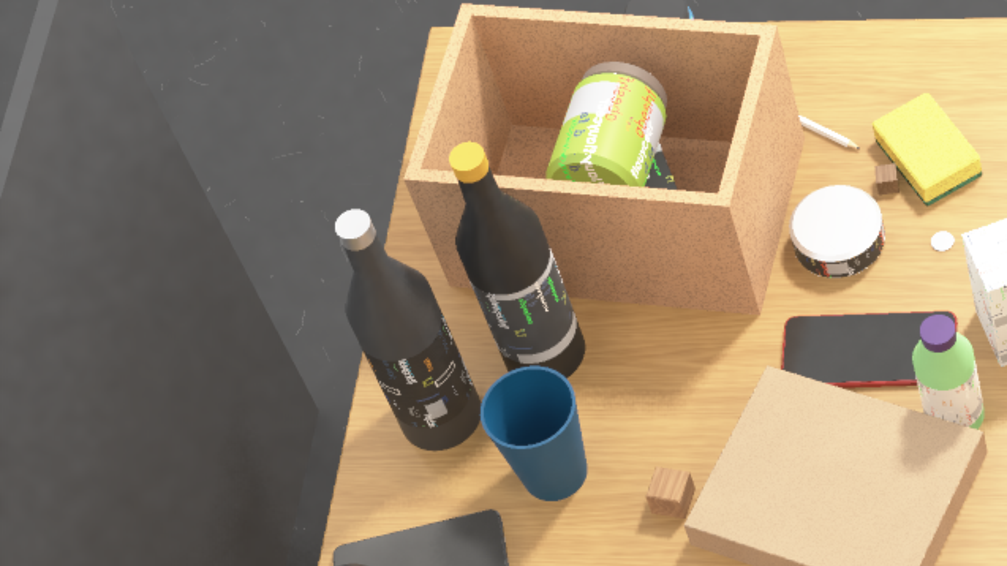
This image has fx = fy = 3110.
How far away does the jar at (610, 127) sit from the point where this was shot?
Close to 276 centimeters.
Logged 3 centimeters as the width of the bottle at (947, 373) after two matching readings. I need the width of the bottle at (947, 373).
3 centimeters
